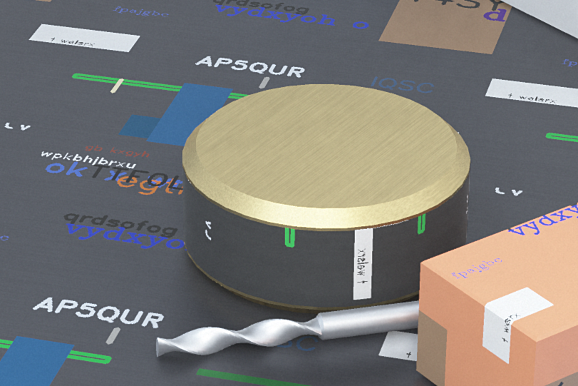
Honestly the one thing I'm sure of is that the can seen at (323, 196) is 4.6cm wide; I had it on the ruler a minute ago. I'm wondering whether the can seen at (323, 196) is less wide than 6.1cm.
Yes
